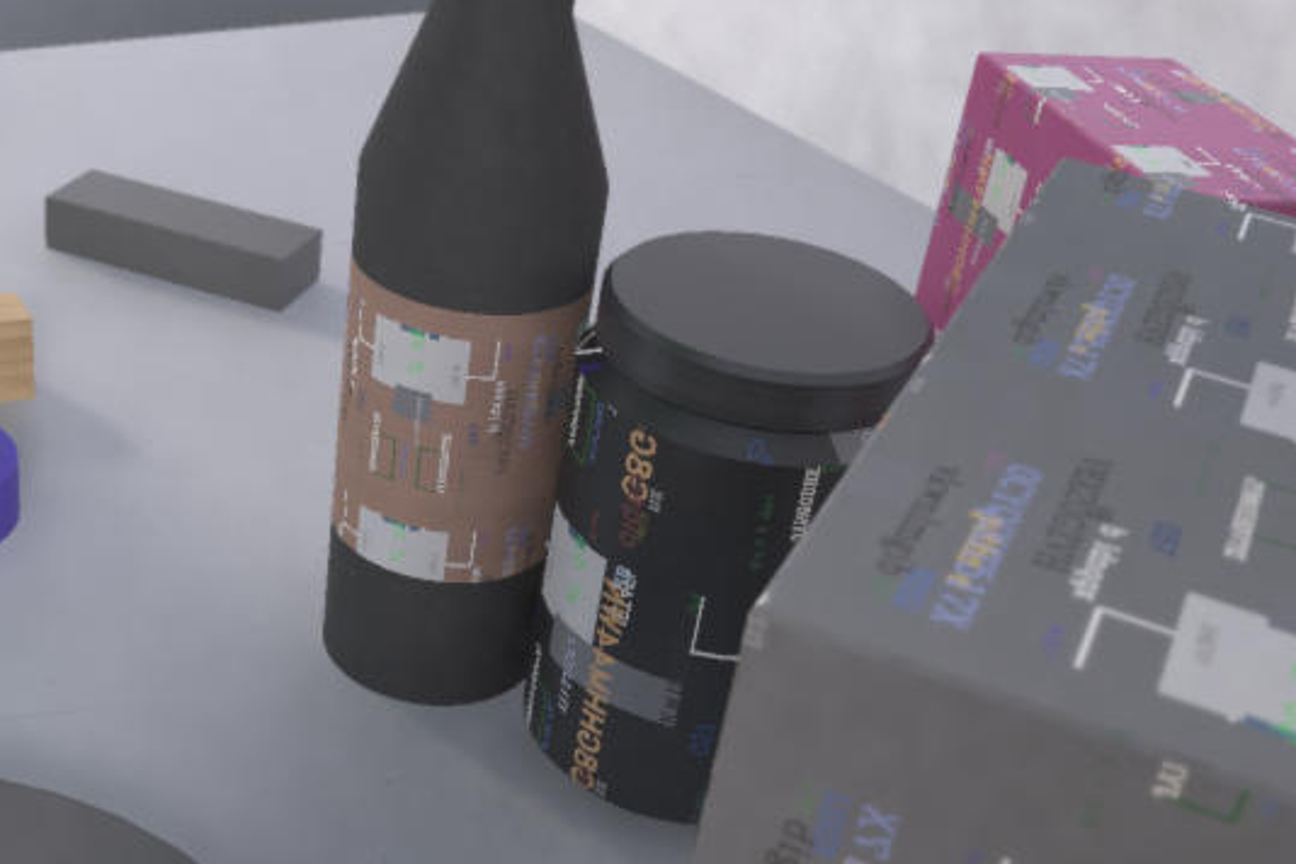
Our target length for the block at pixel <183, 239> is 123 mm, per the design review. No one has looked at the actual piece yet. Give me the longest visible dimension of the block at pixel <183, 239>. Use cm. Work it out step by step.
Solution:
Distance from the camera ≈ 68.5 cm
Opposite edges: (45, 203), (318, 275)
Span in pixels = √((318 - 45)² + (275 - 203)²) = 282 px
Focal length ≈ 1860 px
Physical span = distance from the camera × span in pixels / focal length = 68.5 × 282 / 1860 = 10.4 cm
